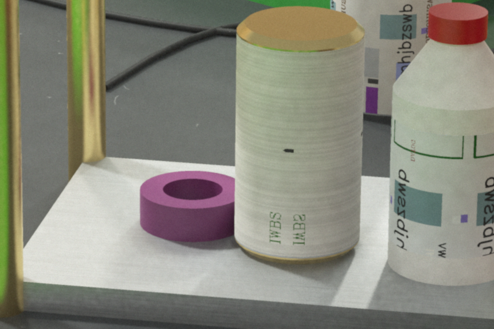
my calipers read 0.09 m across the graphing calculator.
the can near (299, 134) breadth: 0.07 m.
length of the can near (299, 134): 0.13 m.
